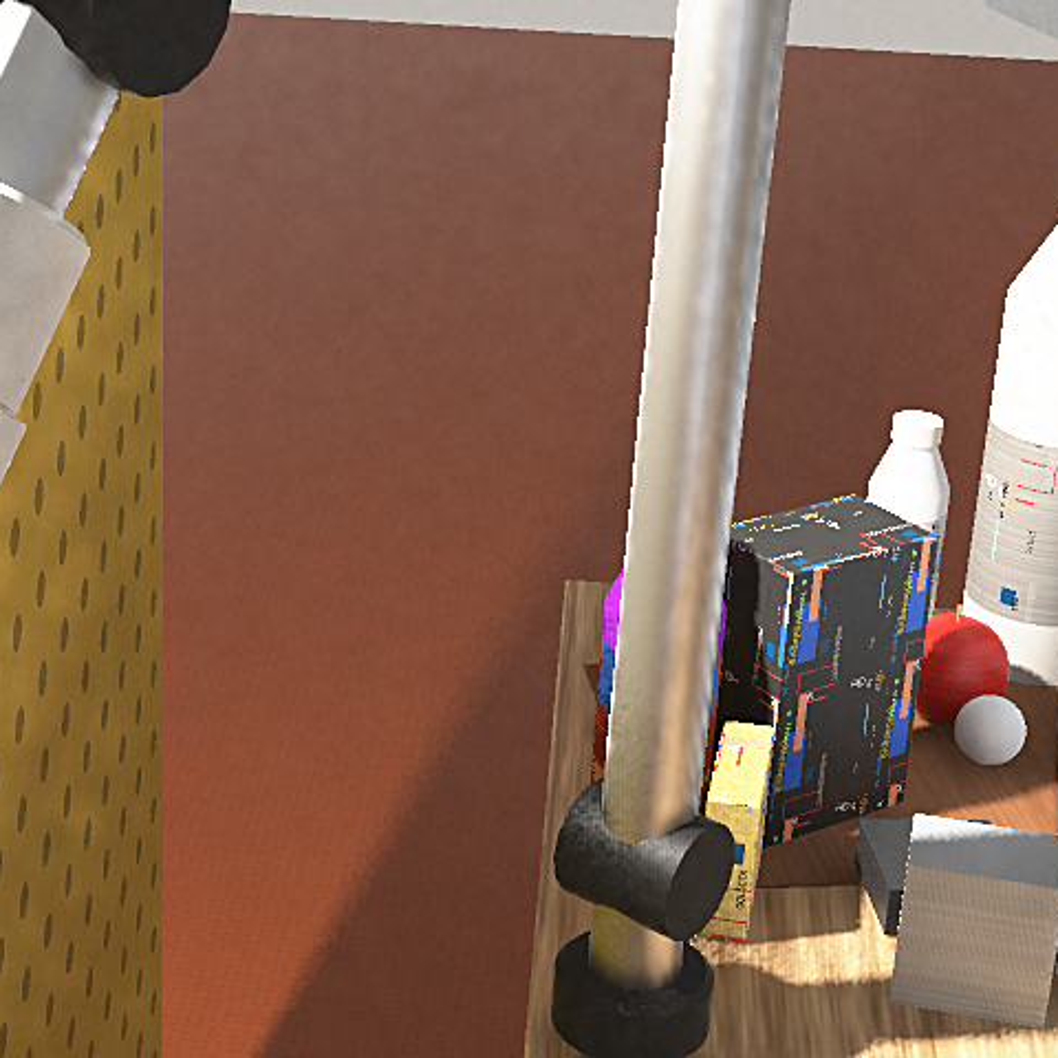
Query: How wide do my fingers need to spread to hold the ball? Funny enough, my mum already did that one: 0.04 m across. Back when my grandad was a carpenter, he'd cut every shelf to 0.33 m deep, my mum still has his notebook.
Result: 0.04 m
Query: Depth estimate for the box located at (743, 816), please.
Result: 1.31 m
